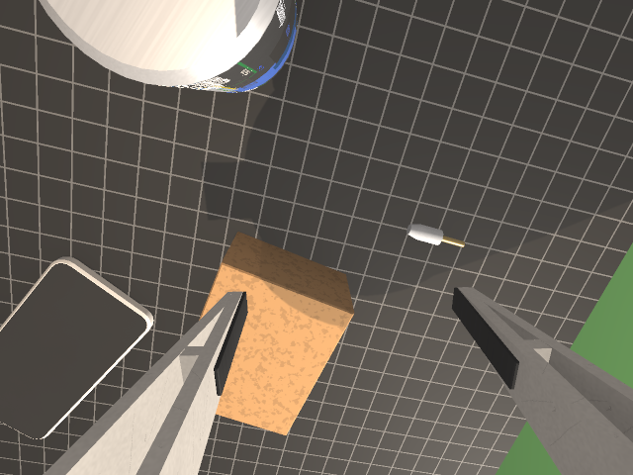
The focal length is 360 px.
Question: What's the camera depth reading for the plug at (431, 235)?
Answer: Its depth is about 23.4 cm.

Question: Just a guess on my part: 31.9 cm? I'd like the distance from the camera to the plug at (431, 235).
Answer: It's roughly 23.4 cm from the lens.

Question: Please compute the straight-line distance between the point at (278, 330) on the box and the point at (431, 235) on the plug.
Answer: Roughly 11.4 cm in a straight line.

